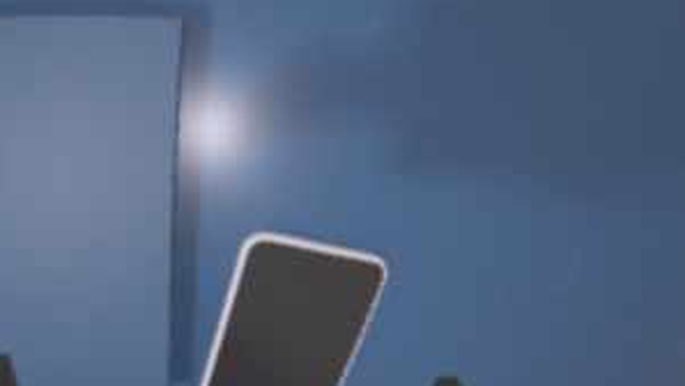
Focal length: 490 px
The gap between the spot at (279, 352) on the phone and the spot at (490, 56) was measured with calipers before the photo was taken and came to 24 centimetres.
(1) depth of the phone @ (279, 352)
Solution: Approx. 30.8 centimetres.
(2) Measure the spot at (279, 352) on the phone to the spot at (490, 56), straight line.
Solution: 24 centimetres.
